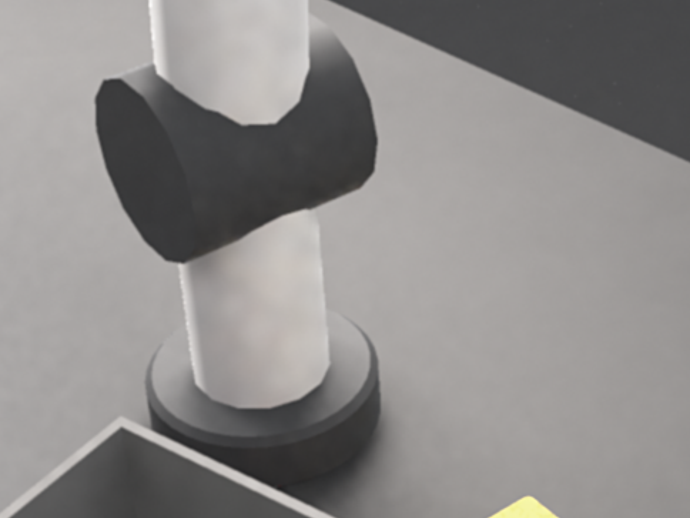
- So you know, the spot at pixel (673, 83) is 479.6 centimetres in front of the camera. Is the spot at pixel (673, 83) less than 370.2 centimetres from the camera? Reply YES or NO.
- NO
